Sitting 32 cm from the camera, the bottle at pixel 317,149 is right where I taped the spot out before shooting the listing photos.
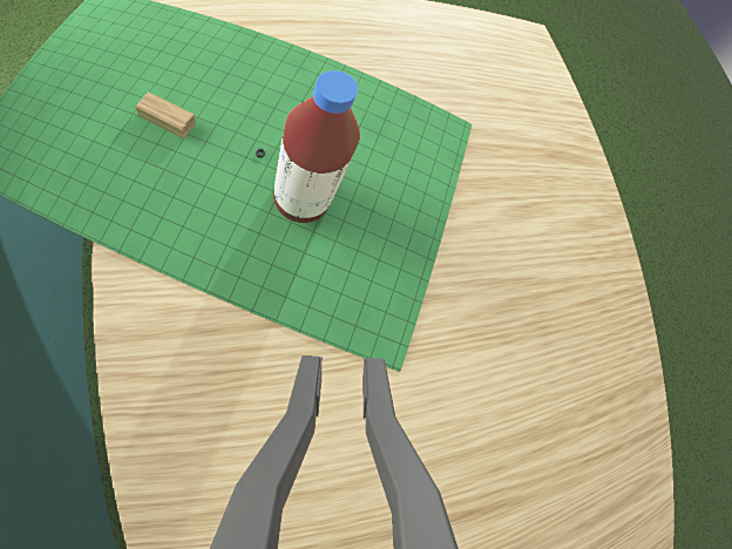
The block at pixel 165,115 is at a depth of 42 cm.
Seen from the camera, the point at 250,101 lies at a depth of 47 cm.
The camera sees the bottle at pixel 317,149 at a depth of 32 cm.
